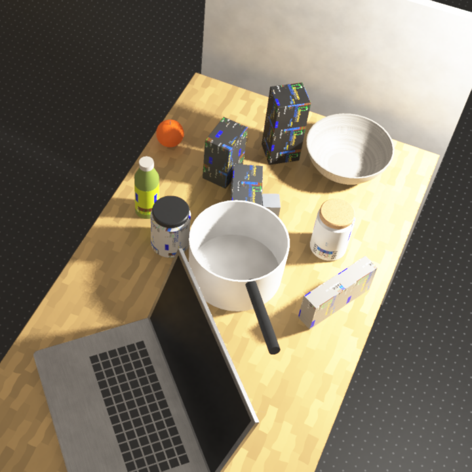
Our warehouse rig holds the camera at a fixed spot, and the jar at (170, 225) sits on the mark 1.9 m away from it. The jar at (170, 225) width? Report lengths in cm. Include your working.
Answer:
Distance from the camera ≈ 190.0 cm (as stated)
Edges: (151, 226), (189, 226)
Size in pixels = 189 - 151 = 38 px
Focal length ≈ 850 px
Actual size = distance from the camera · size in pixels / focal length = 190.0 · 38 / 850 = 8.5 cm
